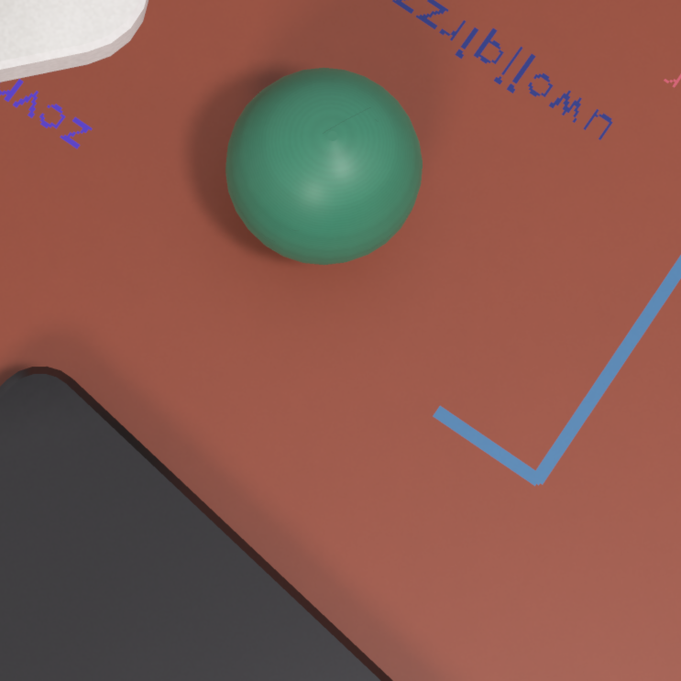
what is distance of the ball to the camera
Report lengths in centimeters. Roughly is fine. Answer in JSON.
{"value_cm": 54}
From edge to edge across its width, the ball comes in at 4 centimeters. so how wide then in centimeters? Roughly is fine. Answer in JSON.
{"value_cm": 4}
